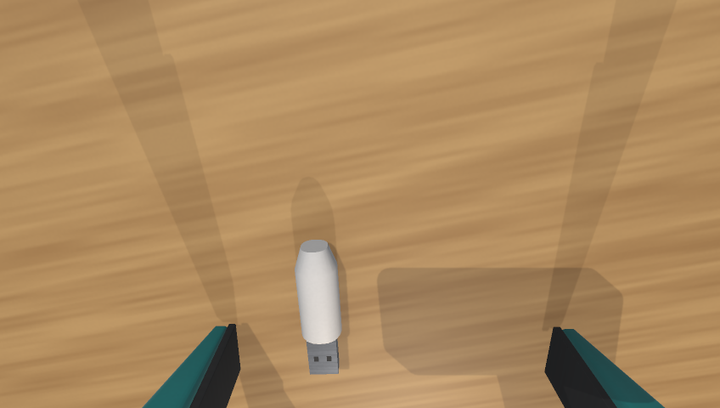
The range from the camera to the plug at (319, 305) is 10.9cm.
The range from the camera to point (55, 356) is 13cm.
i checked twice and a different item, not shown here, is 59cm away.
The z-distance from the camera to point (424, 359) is 12.9cm.
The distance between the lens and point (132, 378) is 13.3cm.
